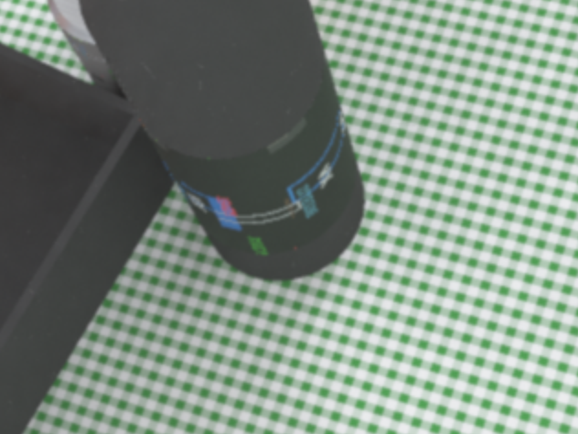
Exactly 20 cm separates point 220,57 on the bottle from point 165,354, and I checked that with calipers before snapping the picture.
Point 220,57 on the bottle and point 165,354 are 20 cm apart.
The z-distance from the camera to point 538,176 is 62.5 cm.
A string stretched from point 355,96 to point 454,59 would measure 4.5 cm.
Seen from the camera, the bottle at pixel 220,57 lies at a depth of 45.5 cm.
